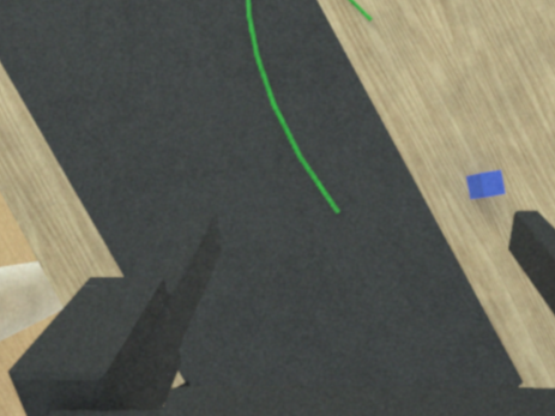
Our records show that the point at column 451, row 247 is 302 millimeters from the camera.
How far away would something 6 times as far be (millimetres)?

That comes to 1812 millimeters.

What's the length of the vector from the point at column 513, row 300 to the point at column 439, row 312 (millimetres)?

I get 61 millimeters.

